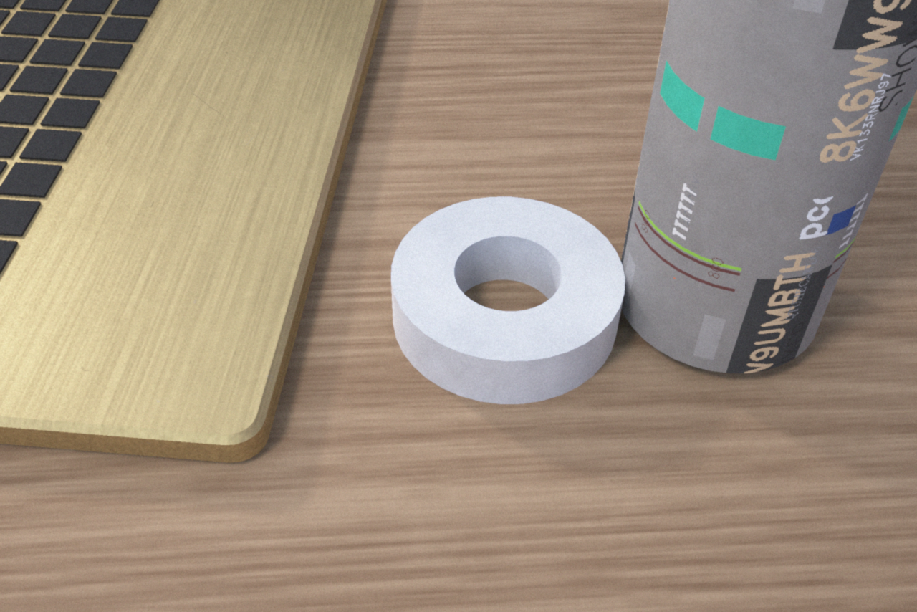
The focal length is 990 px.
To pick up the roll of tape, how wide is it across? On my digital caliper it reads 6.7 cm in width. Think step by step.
Physical span = 6.7 cm (given)
No estimate is needed, so the answer is 6.7 cm.
